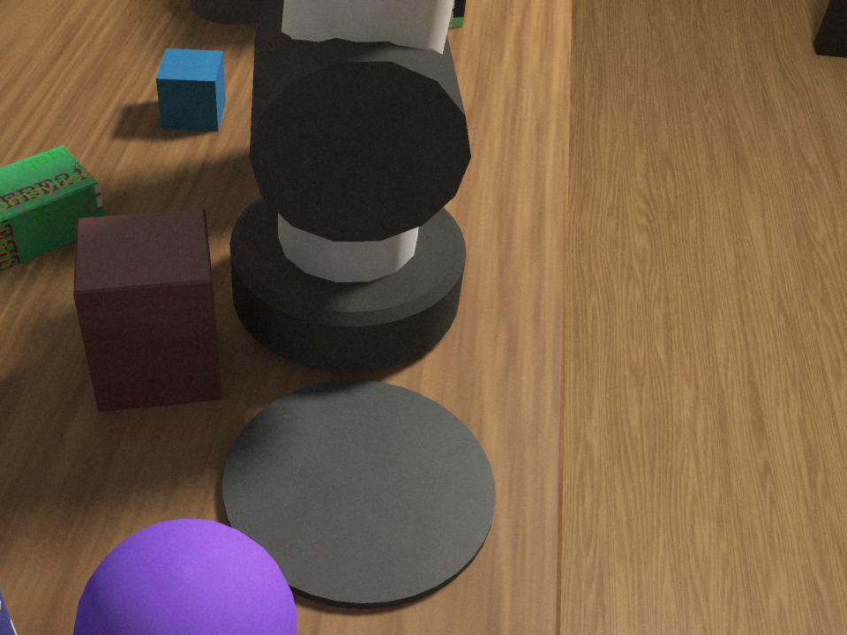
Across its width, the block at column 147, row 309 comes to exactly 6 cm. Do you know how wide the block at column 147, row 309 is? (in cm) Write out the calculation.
True span ≈ 6.0 cm (your figure)
So the width is 6.0 cm.
